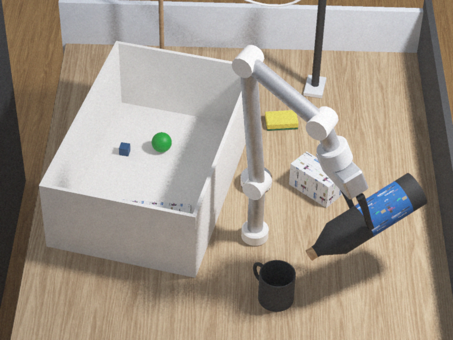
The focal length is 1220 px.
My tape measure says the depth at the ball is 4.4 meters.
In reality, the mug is 0.1 meters wide.
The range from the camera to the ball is 4.4 meters.
